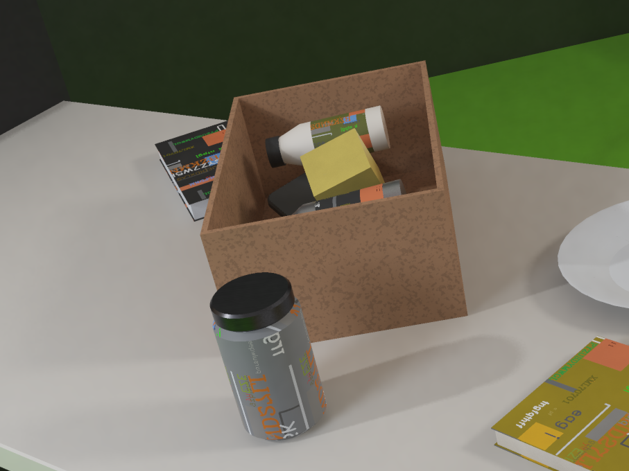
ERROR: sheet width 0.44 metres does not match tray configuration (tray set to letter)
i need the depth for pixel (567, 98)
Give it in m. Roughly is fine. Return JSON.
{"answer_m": 3.25}
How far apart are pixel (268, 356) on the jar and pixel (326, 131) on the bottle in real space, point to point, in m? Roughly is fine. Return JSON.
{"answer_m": 0.35}
